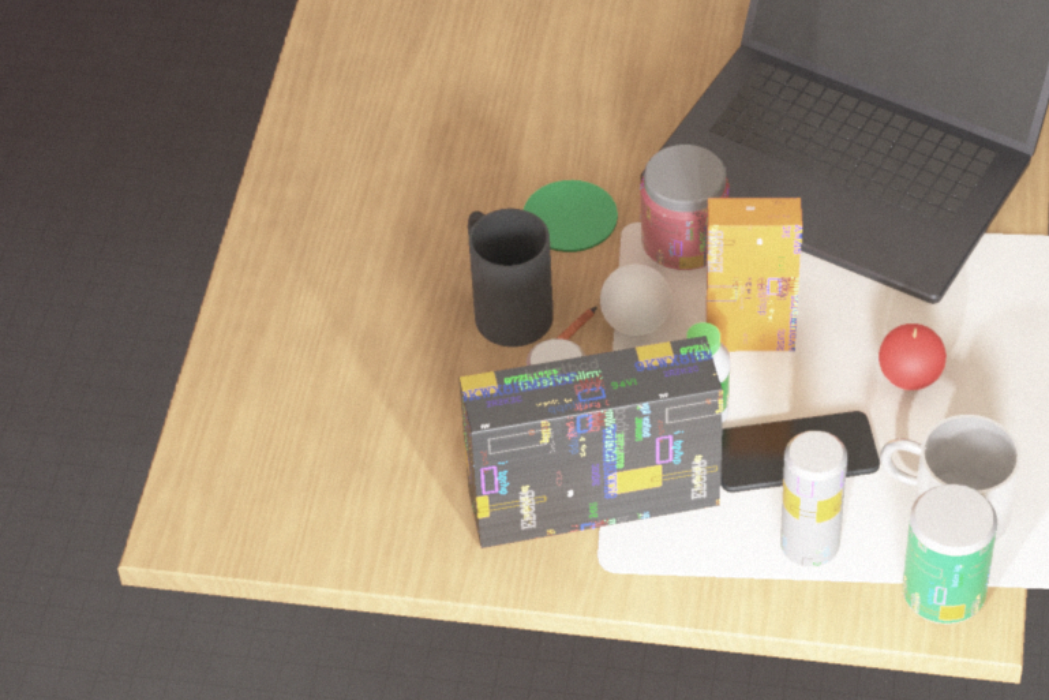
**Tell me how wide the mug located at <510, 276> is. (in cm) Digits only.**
7

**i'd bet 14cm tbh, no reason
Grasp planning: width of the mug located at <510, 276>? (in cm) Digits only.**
7

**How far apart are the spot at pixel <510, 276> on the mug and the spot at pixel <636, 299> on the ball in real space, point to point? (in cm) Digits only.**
12

